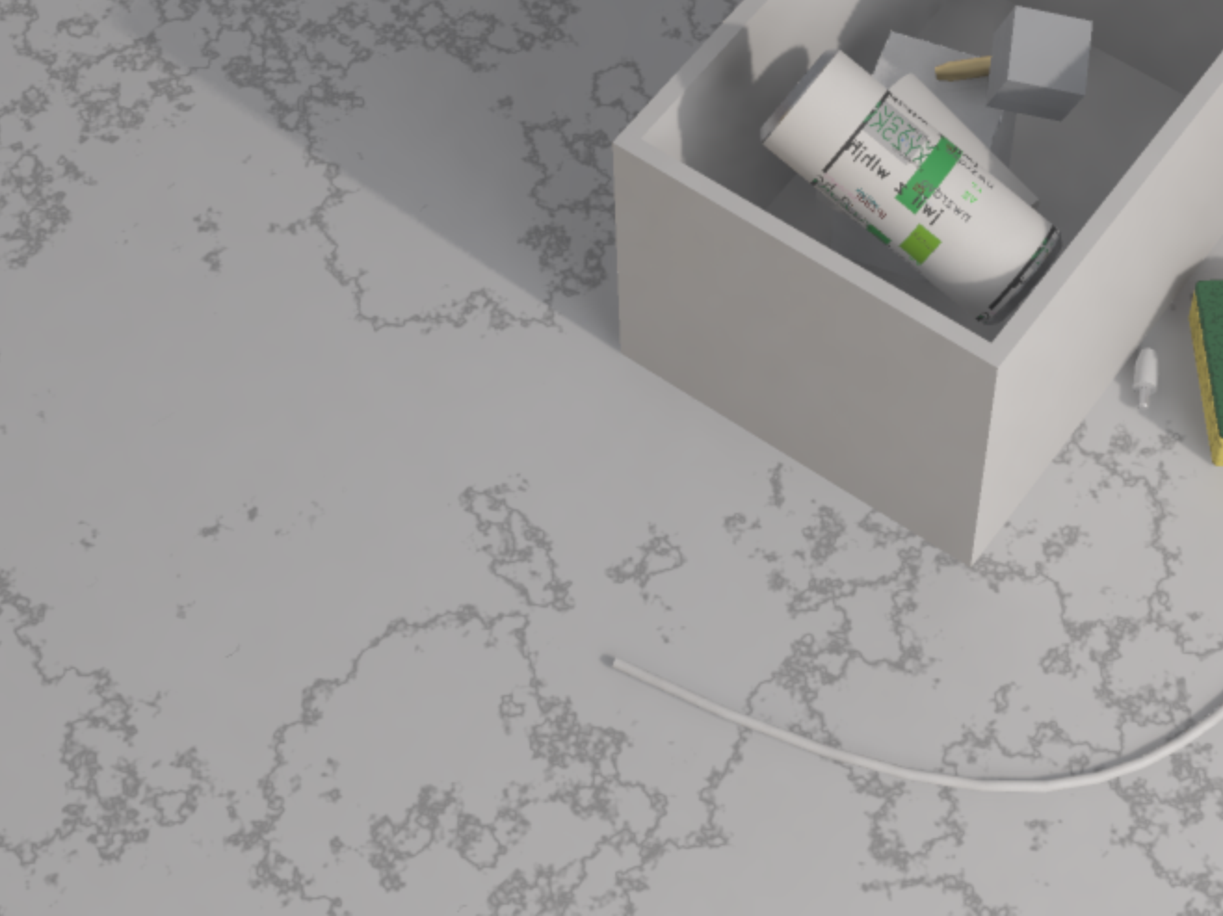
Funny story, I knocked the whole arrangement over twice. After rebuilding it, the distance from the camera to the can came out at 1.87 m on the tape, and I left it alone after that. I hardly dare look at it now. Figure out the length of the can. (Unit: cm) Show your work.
Depth = 187.0 cm (your figure)
Edge pixels: (792, 89), (1032, 286)
Span in the image = √((1032 - 792)² + (286 - 89)²) = 310 px
Focal length ≈ 3190 px
Physical span = depth × span in the image / focal length = 187.0 × 310 / 3190 = 18.2 cm
